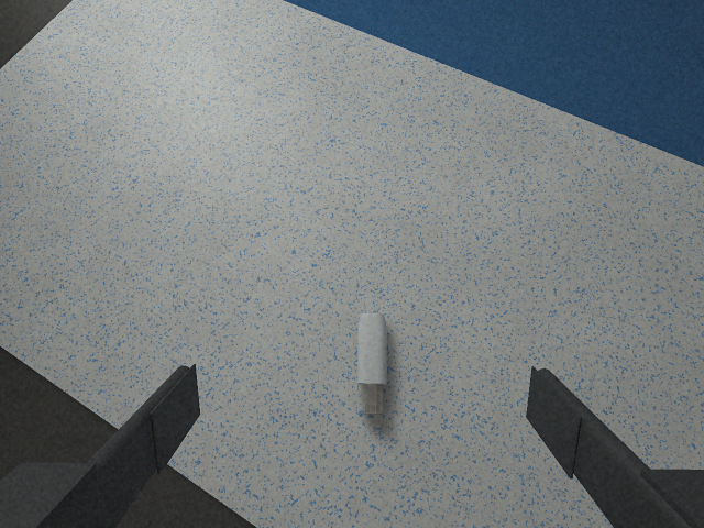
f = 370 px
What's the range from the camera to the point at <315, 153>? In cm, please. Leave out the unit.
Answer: 25.7
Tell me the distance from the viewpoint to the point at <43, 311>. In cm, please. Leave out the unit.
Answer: 22.7
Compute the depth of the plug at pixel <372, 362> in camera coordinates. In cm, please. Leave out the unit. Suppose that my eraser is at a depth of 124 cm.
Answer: 20.1
